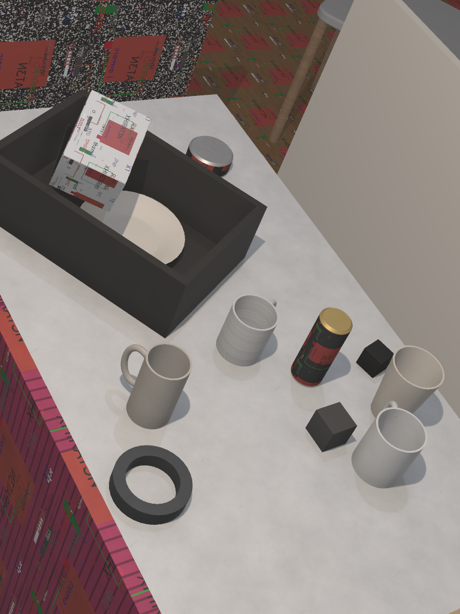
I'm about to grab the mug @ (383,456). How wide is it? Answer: 8 centimetres
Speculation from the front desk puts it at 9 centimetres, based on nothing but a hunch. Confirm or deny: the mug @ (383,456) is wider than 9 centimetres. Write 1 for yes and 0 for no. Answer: 0
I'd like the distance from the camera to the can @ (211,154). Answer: 190 centimetres
